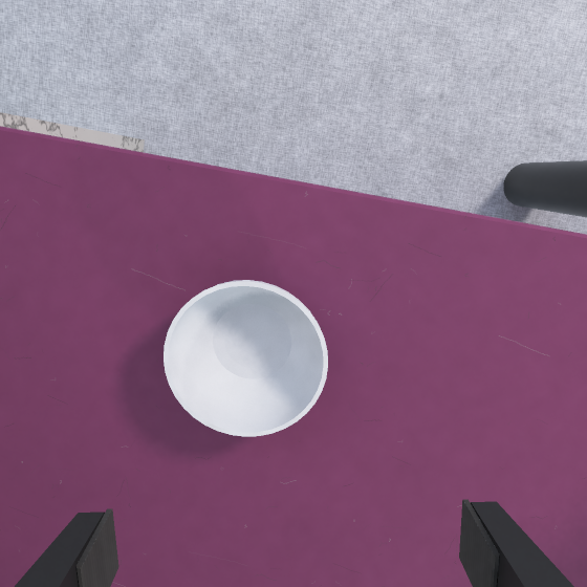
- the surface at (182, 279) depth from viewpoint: 0.354 meters.
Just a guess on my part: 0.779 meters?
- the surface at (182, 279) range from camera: 0.354 meters.
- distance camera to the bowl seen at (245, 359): 0.362 meters.
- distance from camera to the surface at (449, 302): 0.352 meters.
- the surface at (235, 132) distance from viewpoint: 1.05 meters.
